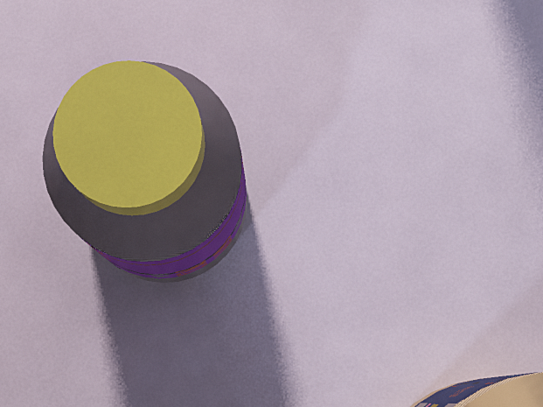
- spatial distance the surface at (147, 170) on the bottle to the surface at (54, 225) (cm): 10.8
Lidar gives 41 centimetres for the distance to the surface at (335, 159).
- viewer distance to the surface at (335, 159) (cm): 41
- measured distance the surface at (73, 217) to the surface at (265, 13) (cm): 10.9
